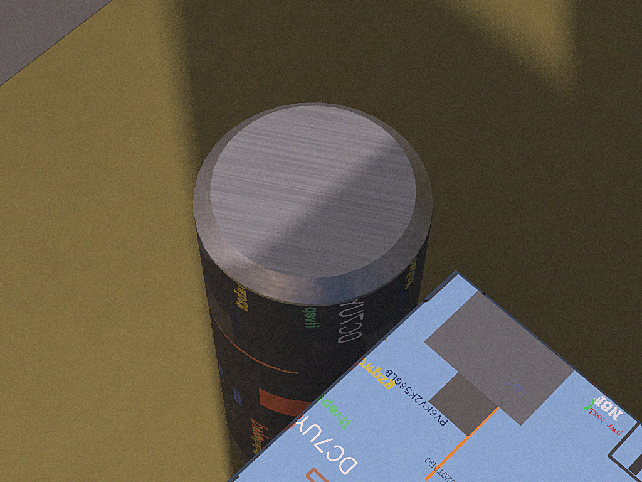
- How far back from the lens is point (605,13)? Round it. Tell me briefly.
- The depth is 0.46 m.
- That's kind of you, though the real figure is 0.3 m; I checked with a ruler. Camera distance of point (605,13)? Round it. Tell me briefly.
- 0.3 m.
